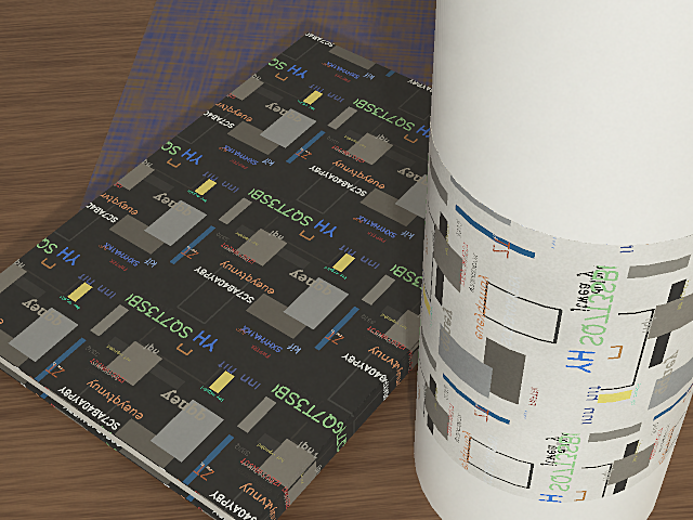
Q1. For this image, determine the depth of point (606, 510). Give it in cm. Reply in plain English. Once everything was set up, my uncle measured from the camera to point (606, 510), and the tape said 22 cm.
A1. That's 22 cm.

